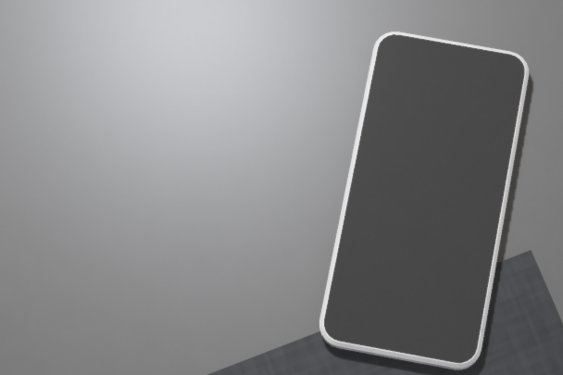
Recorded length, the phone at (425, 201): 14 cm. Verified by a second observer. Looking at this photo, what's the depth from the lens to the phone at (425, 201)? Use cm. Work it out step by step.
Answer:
True size ≈ 14.0 cm (from the question)
Opposite edges: (396, 359), (453, 42)
Size in the image = sqrt((453 - 396)^2 + (359 - 42)^2) = 322 px
Focal length ≈ 1340 px
Depth = focal length * true size / size in the image = 1340 * 14.0 / 322 = 58.3 cm
